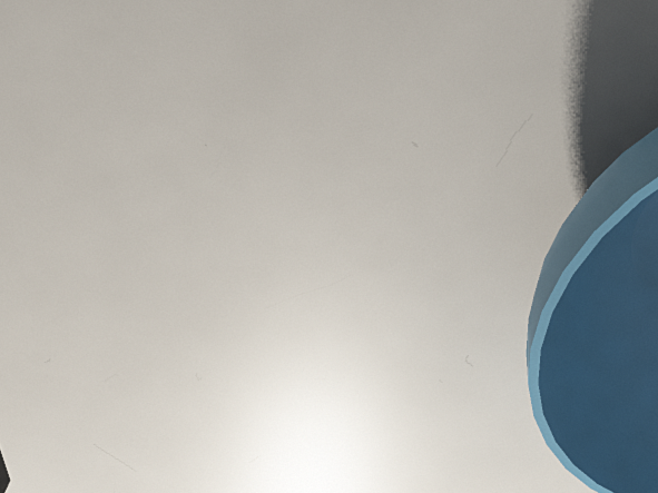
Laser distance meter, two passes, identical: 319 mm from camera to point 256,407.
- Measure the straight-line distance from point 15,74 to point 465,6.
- 134 mm.
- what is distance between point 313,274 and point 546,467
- 143 mm.
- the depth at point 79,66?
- 239 mm.
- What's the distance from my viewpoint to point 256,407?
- 319 mm.
